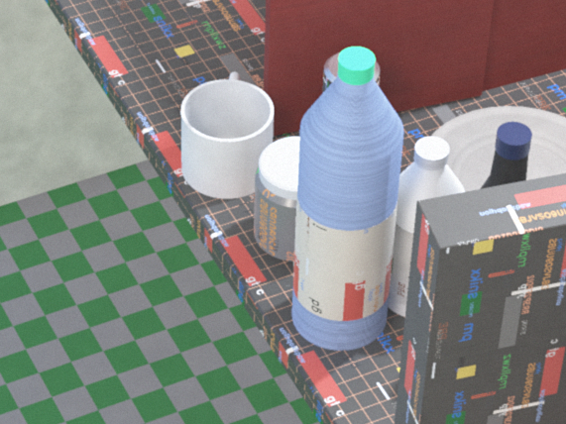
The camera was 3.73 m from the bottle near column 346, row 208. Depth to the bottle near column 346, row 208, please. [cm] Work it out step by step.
Depth ~ 373.0 cm (given)
No estimate is needed, so the answer is 373.0 cm.
